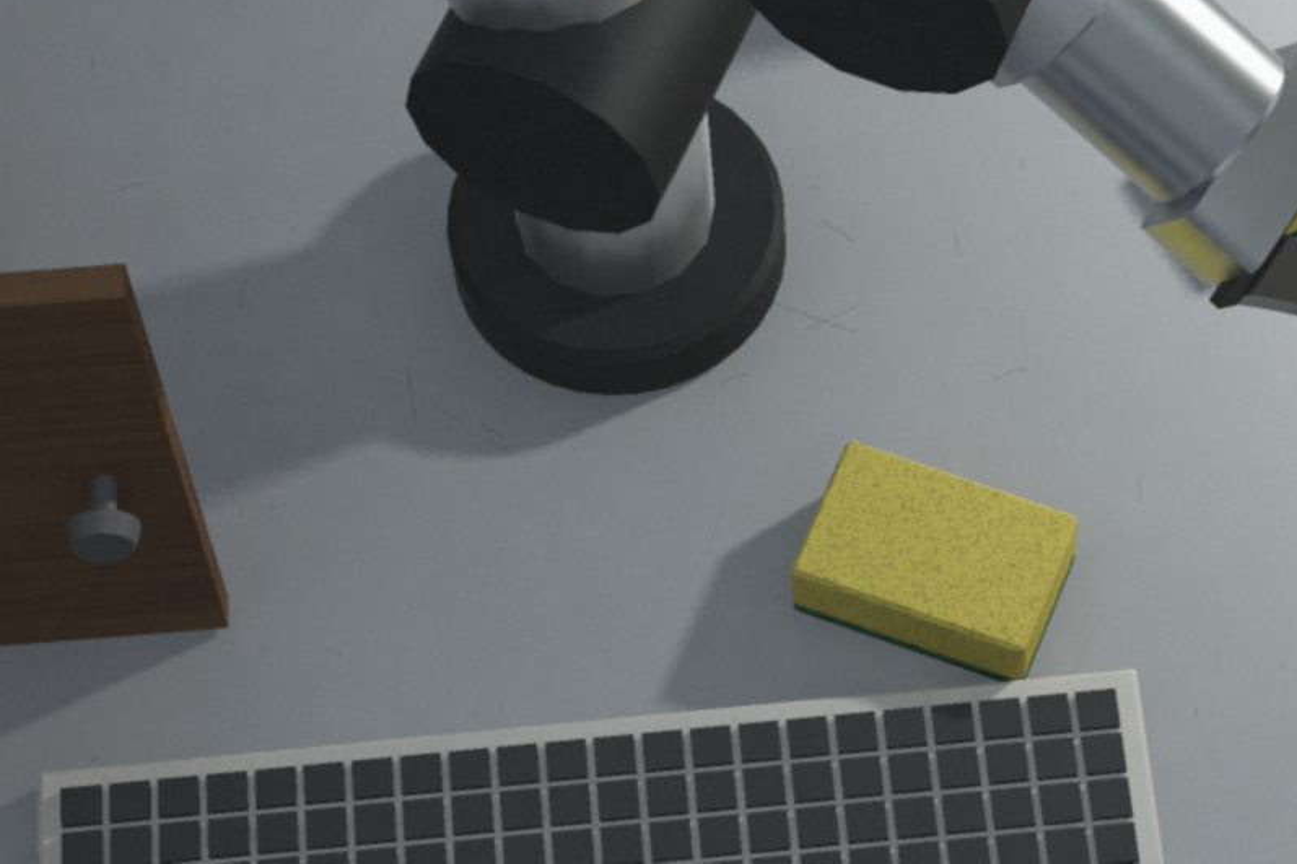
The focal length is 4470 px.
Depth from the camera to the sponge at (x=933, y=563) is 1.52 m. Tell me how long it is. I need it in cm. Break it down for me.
Distance from the camera = 152.0 cm, as given
Edge pixels: (812, 520), (1055, 605)
Size in pixels = √((1055 − 812)² + (605 − 520)²) = 257 px
True size = distance from the camera × size in pixels ÷ focal length = 152.0 × 257 ÷ 4470 = 8.7 cm
